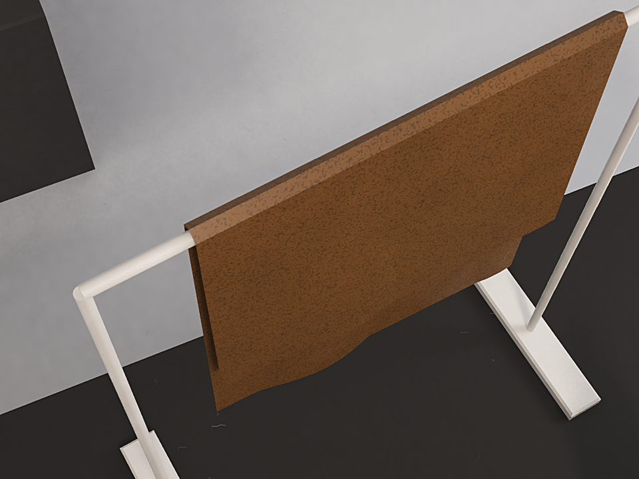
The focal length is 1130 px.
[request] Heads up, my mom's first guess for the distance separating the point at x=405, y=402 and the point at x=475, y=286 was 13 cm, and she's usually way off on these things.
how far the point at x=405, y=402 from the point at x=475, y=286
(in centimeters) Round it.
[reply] 12
